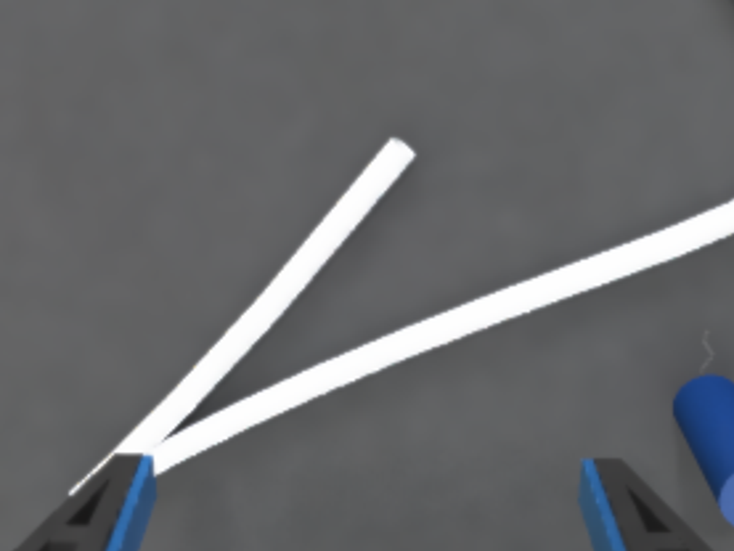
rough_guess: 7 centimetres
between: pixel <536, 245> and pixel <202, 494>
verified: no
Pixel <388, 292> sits 19 centimetres from the camera.
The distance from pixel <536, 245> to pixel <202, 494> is 9 centimetres.
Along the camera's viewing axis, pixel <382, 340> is 19 centimetres out.
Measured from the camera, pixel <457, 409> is 20 centimetres away.
